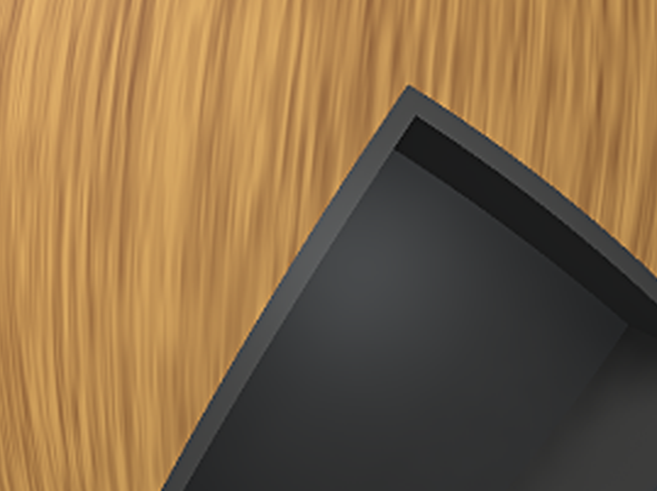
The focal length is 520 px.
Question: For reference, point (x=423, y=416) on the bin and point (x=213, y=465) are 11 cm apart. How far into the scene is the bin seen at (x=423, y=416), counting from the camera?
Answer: That's 23.8 cm.

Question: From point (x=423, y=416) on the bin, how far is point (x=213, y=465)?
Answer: 11 cm, as you mentioned.

